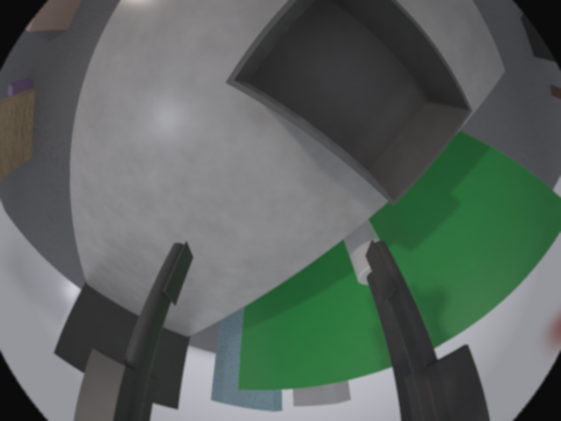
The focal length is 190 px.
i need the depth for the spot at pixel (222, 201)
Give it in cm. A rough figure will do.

30

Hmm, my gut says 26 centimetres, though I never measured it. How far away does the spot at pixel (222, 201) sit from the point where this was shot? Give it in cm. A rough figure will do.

30

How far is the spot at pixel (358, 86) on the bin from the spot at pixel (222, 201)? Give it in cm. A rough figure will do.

26

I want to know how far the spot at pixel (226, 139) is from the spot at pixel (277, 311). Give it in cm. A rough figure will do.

86

